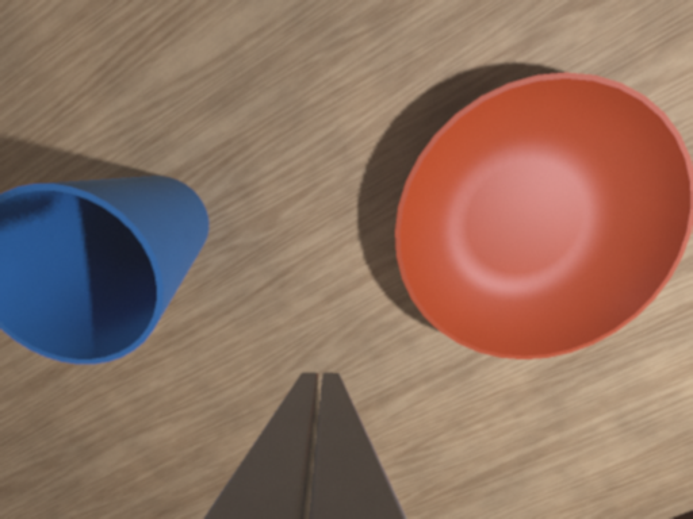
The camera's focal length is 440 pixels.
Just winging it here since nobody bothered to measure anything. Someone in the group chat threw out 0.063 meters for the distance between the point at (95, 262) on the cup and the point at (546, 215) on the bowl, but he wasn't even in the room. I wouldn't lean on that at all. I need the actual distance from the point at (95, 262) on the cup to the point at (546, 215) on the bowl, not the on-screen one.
In the real scene, the point at (95, 262) on the cup and the point at (546, 215) on the bowl are separated by 0.301 meters, point to point.
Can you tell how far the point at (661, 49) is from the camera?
The point at (661, 49) has a depth from the camera of 0.274 meters.
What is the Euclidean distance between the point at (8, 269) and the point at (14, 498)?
Going straight from the point at (8, 269) to the point at (14, 498) covers 0.309 meters.
